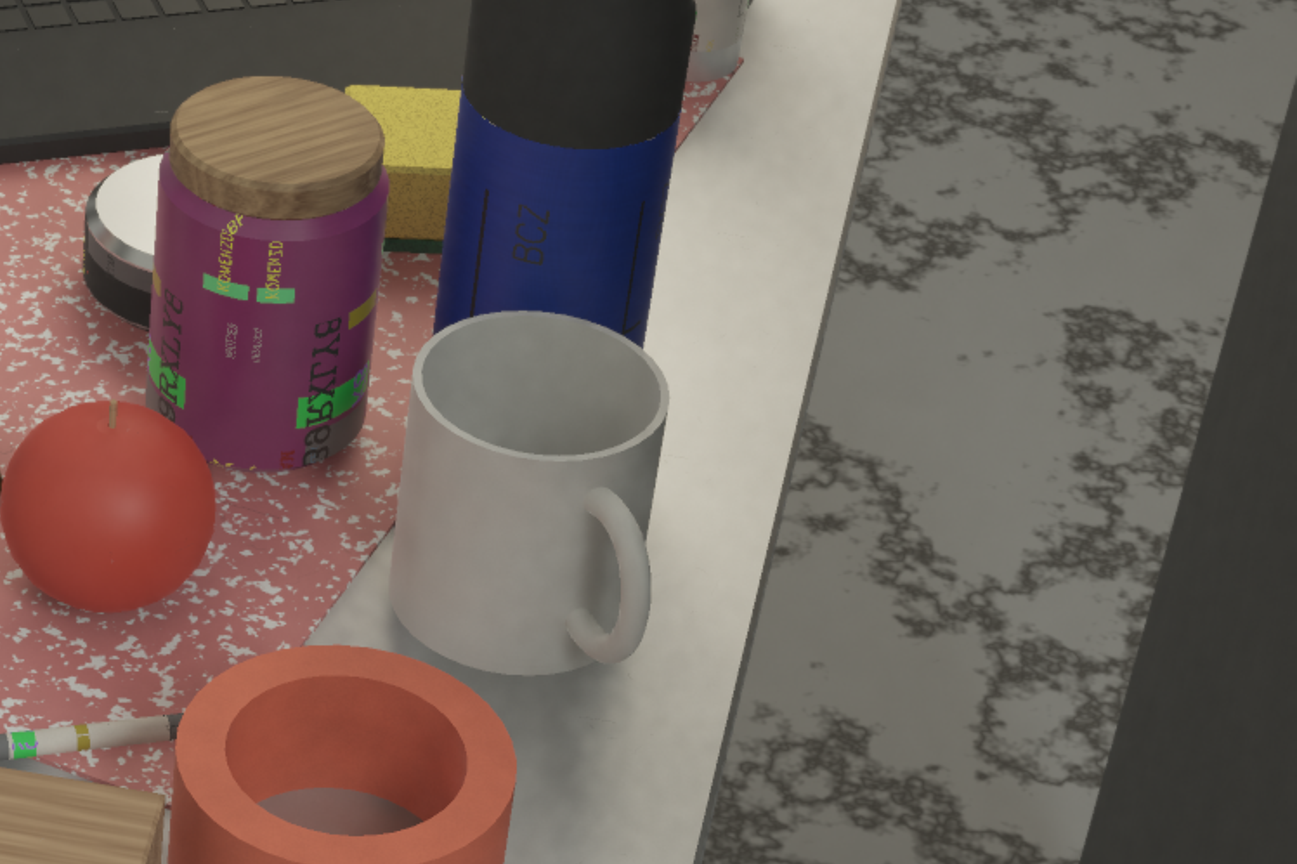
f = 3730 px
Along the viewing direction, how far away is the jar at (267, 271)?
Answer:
The jar at (267, 271) has a depth from the camera of 1.29 m.
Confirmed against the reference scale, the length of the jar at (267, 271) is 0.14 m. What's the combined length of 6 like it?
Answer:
That would be 0.84 m.
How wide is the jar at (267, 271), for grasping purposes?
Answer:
The width of the jar at (267, 271) is 0.08 m.
